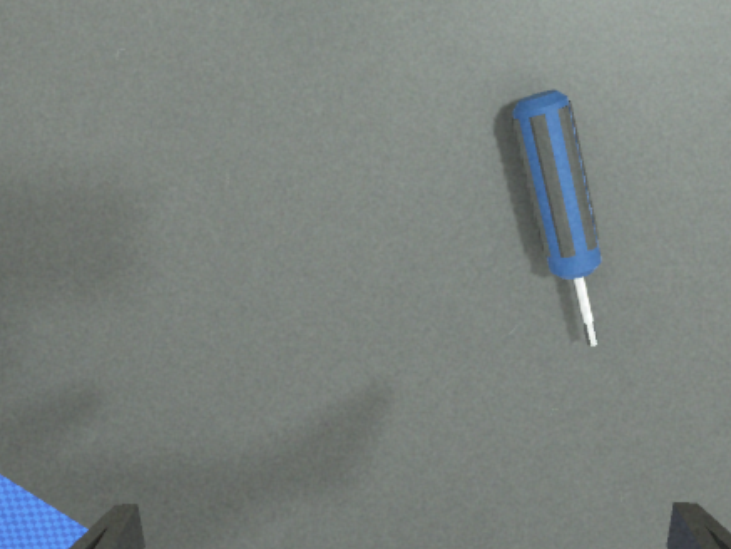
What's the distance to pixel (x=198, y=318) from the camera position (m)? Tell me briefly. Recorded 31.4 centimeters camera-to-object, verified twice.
Based on your figure, 0.314 meters.
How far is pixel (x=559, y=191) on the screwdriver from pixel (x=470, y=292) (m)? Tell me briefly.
It comes to 0.064 meters.
